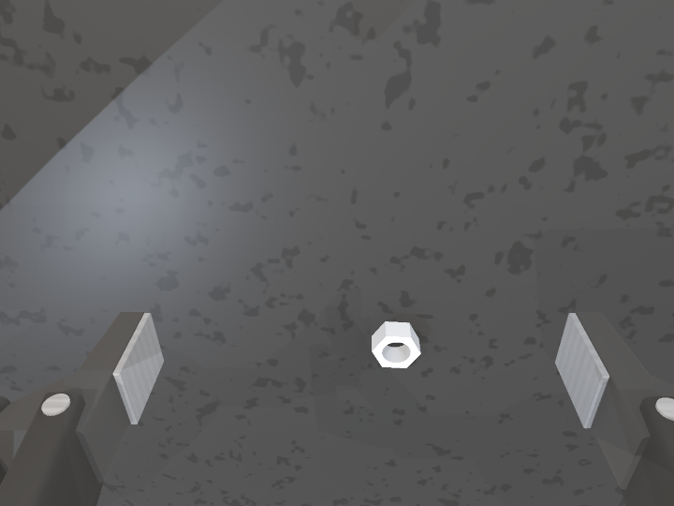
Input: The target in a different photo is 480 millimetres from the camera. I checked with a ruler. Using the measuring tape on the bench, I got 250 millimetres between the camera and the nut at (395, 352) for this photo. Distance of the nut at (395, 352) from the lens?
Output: 250 millimetres
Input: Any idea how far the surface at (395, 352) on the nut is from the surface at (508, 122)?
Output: 118 millimetres
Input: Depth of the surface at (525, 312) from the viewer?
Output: 238 millimetres
